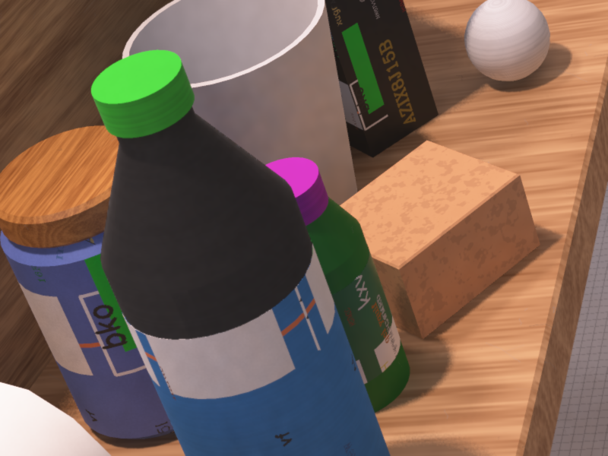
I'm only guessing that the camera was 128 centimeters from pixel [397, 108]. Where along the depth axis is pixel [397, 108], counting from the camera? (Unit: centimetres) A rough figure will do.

93 centimeters

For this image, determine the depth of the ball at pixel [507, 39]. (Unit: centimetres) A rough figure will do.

92 centimeters

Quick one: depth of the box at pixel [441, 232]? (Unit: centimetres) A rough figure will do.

80 centimeters

